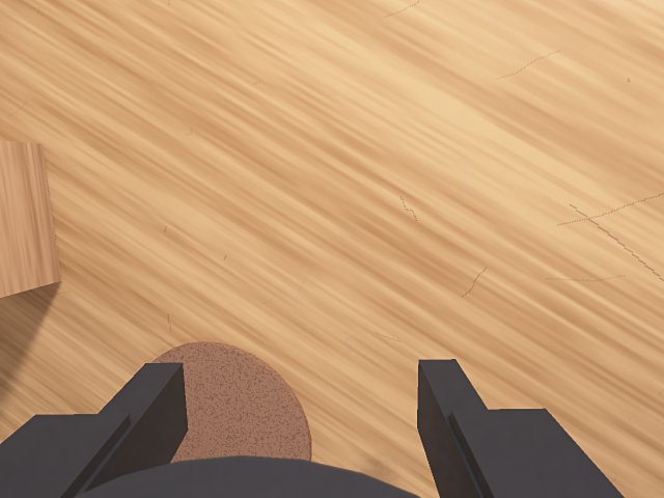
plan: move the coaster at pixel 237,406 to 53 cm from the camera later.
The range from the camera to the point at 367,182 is 19.1 cm.
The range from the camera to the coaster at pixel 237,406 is 21.9 cm.
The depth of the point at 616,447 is 18.5 cm.
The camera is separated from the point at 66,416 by 9.8 cm.
